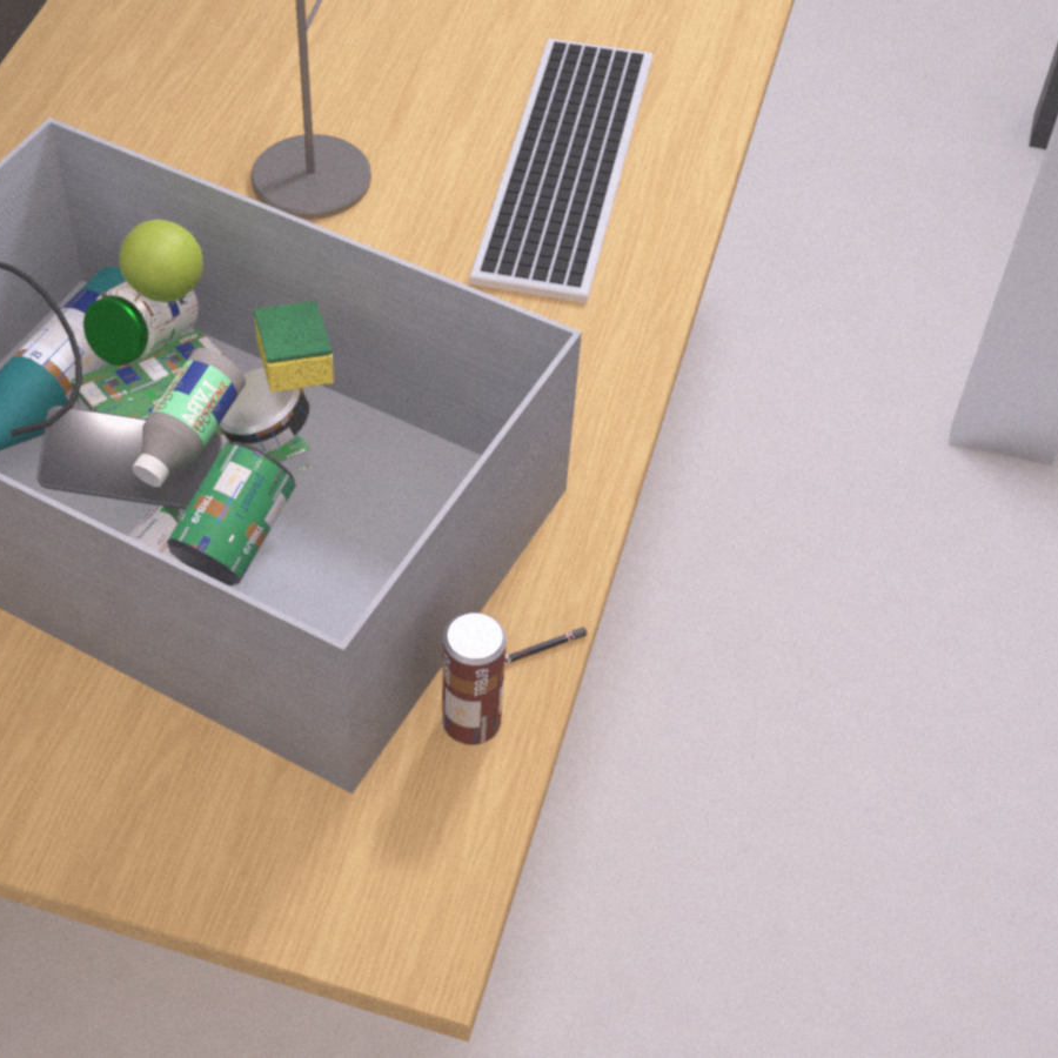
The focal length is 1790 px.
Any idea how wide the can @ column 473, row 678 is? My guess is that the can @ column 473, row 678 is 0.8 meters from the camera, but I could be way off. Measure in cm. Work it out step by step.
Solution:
Depth ≈ 151.4 cm
Endpoints: (442, 677), (503, 679)
Span in pixels = √((503 − 442)² + (679 − 677)²) = 61 px
Real span = depth × span in pixels / focal length = 151.4 × 61 / 1790 = 5.2 cm
